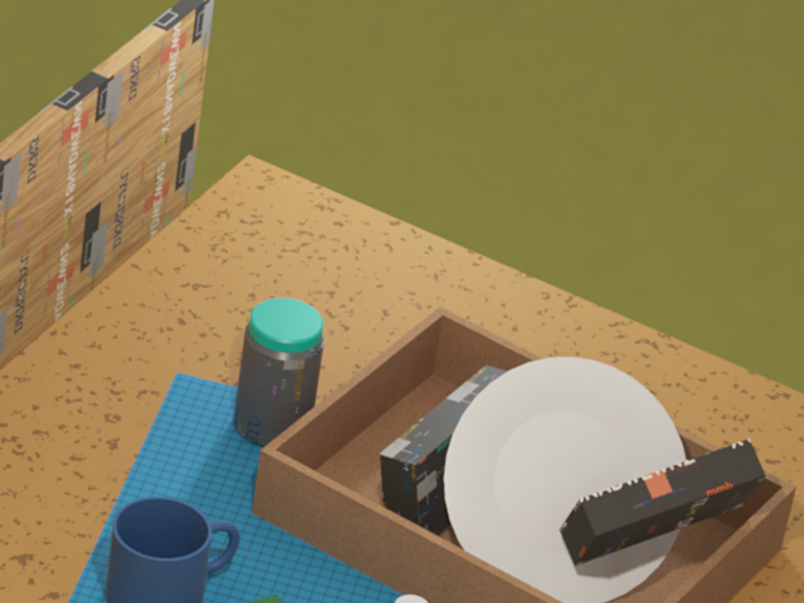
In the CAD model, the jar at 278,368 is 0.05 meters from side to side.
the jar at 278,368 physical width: 0.05 meters
